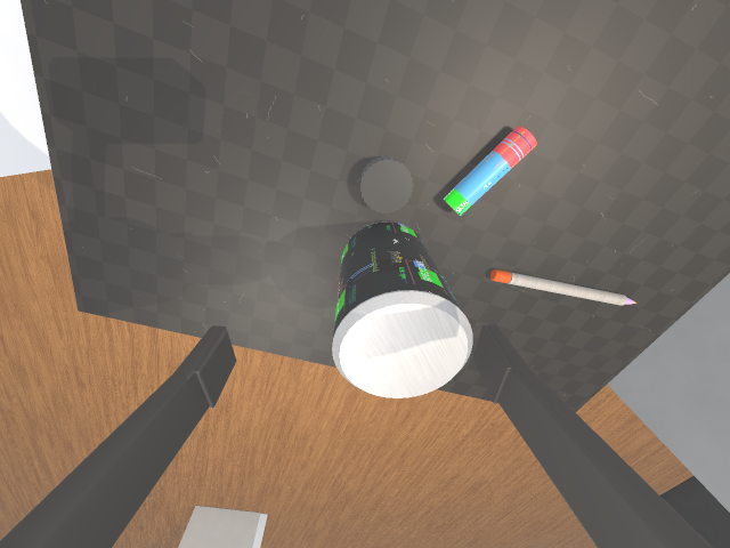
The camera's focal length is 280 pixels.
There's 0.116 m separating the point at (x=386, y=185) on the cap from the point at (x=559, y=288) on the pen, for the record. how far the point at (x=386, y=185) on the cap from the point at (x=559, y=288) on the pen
0.116 m
